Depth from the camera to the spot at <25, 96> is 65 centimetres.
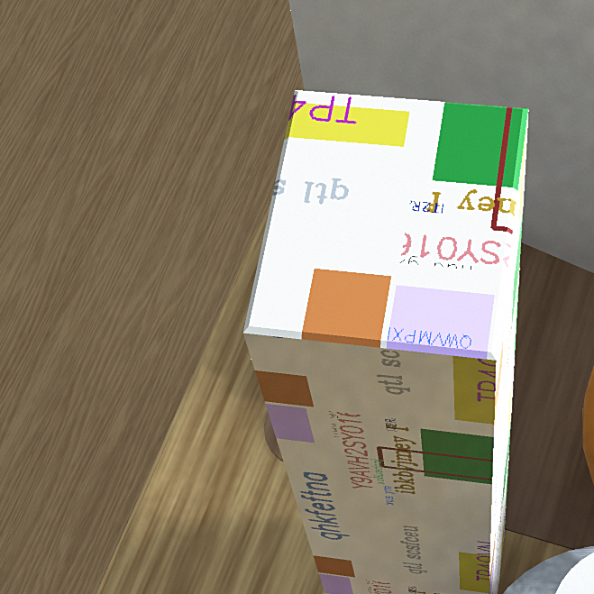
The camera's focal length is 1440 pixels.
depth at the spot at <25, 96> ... 65 centimetres
